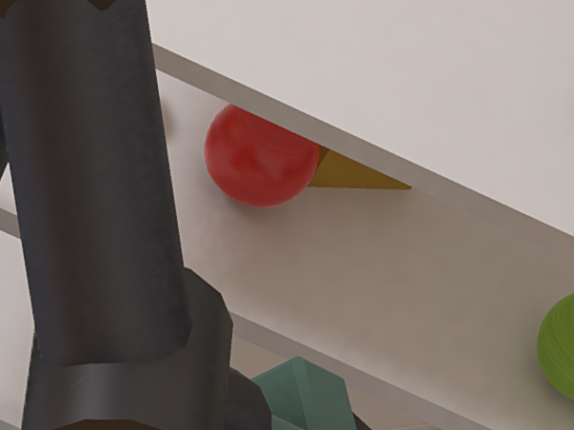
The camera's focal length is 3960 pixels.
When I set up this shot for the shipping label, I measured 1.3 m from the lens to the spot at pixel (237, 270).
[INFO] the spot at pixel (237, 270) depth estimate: 1.3 m
